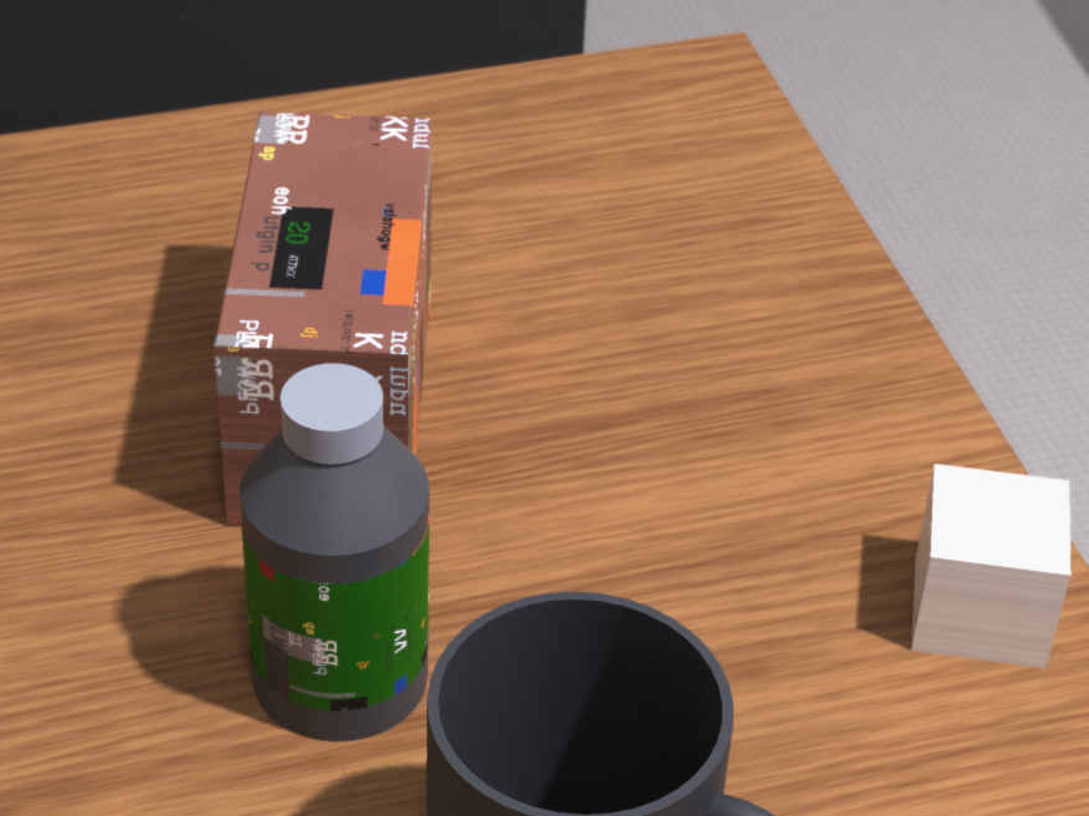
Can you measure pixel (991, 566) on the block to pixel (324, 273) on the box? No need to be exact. 24 cm
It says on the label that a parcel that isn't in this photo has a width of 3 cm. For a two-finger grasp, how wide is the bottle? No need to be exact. 6 cm
